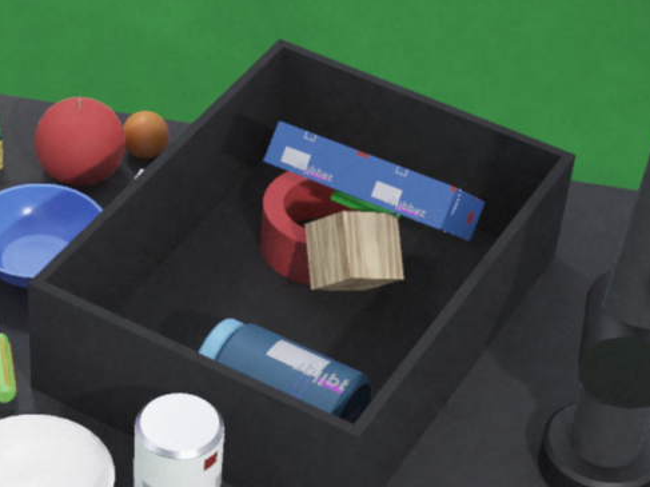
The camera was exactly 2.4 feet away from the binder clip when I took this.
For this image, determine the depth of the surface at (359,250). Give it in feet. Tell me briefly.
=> Depth: 5.4 feet.
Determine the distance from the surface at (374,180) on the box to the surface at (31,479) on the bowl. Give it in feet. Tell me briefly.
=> Somewhere around 1.2 feet.
